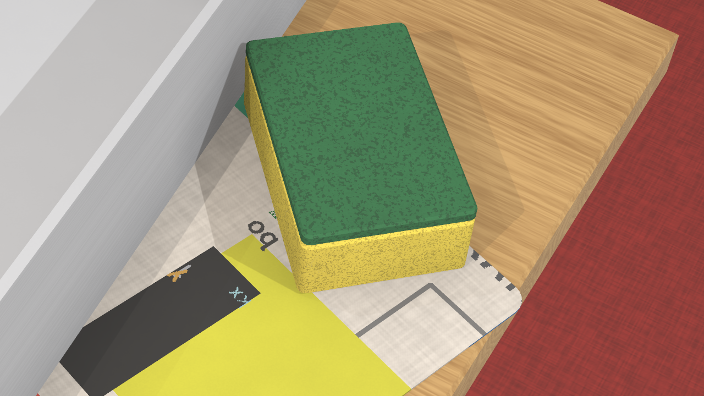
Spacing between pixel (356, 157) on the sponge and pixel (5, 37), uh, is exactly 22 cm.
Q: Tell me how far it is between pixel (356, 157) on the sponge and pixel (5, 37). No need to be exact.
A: Straight line: 22 cm.
